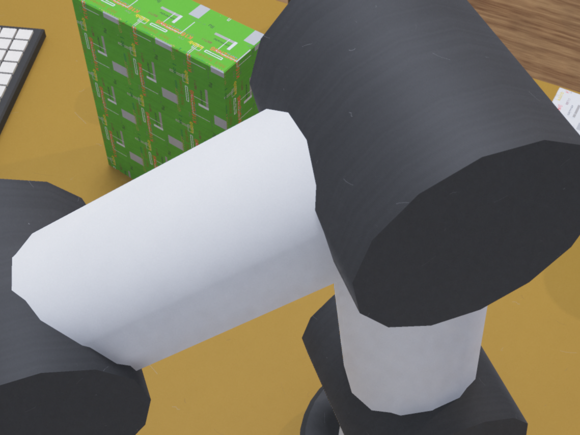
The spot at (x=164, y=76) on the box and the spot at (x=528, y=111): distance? 42.7cm
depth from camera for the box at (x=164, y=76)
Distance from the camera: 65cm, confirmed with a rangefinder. 65cm
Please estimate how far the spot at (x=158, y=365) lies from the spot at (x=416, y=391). 28.8cm
